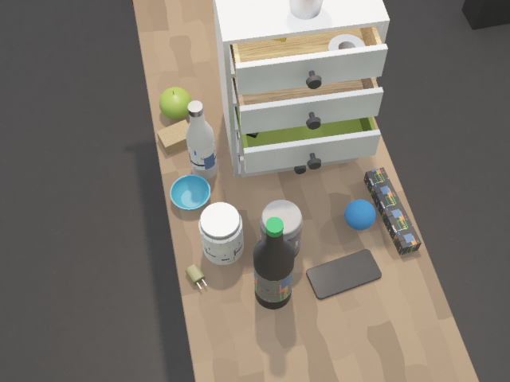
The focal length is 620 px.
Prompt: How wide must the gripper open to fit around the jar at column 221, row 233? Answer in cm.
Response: 8 cm

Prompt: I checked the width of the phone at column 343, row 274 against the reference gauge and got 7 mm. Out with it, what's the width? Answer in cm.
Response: About 7 cm, going by the photo. Is 7 mm a typo?

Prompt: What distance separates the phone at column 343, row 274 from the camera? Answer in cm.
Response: 130 cm

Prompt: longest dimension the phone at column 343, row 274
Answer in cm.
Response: 15 cm

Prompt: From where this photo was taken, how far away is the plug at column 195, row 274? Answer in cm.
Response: 129 cm

